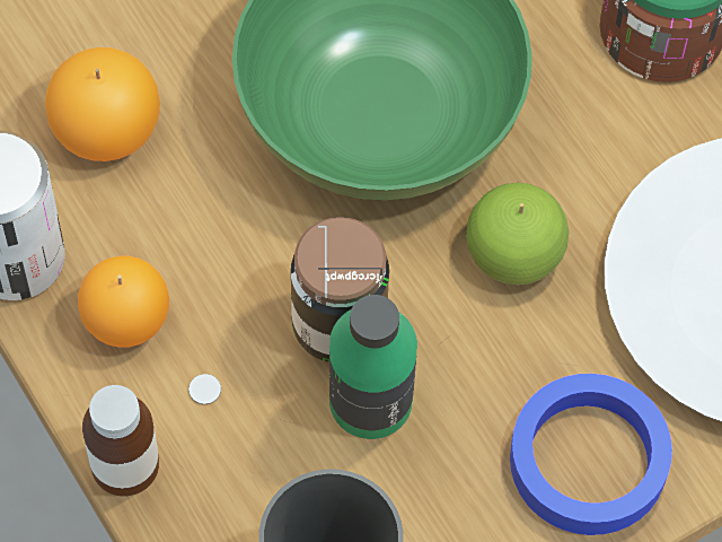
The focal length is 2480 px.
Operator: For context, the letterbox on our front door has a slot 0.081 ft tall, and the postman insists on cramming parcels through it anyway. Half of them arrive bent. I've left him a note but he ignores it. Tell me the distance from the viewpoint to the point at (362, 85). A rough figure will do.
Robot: 6 ft
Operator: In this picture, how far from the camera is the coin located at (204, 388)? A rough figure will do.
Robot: 5 ft
